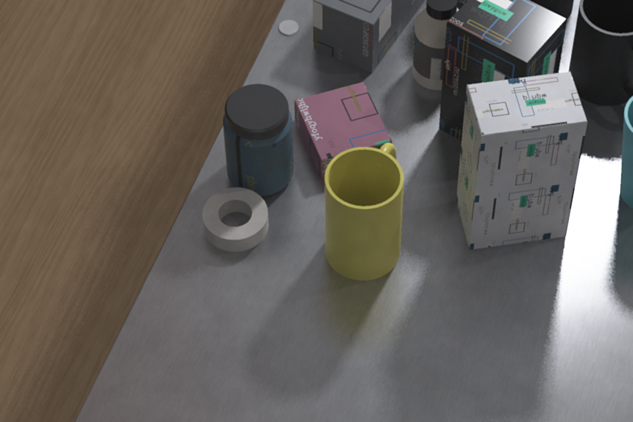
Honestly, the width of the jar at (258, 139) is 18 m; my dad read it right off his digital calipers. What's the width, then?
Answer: About 0.06 m, going by the photo. Is 18 m a typo?
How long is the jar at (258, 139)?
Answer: 0.11 m
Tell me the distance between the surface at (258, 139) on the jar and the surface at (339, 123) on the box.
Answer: 0.12 m
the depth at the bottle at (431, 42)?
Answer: 1.64 m
